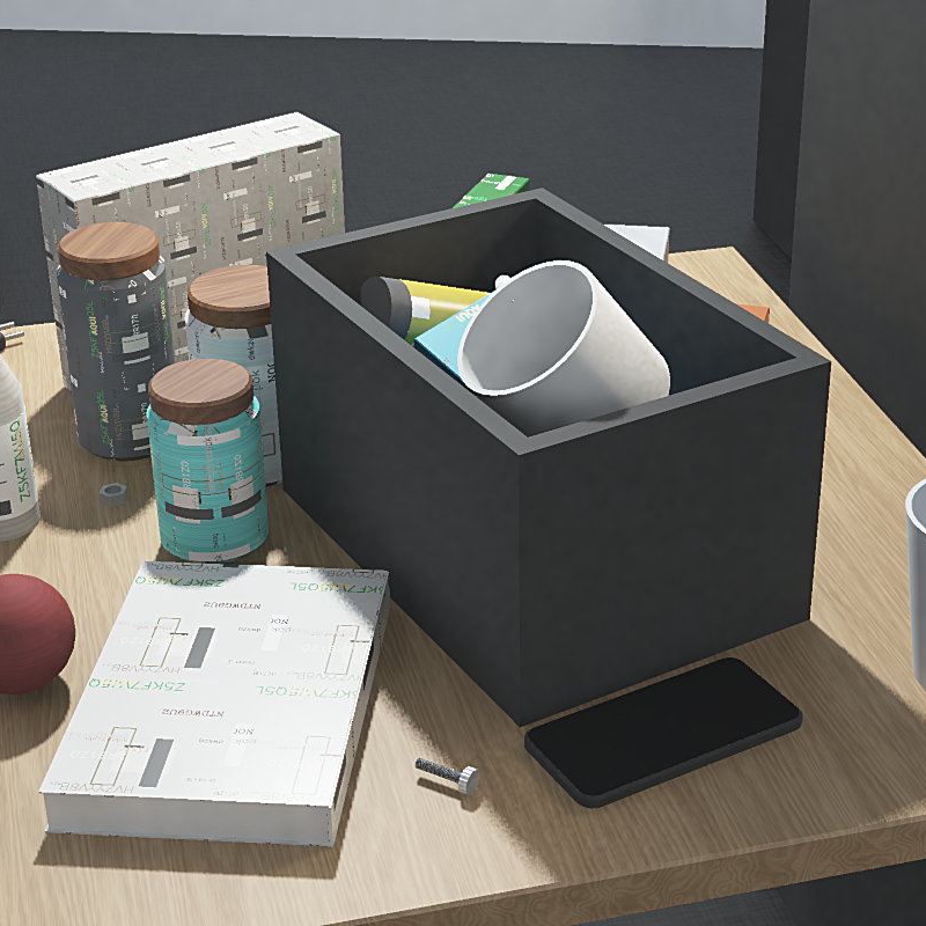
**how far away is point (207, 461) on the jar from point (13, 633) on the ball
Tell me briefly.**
approx 17 cm

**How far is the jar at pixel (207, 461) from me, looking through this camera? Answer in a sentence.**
That's 116.8 cm.

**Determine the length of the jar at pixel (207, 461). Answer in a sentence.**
It measures roughly 12.5 cm.

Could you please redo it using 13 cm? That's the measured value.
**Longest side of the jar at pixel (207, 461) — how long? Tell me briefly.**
13 cm end to end.

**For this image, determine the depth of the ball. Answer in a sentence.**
That's 109.6 cm.

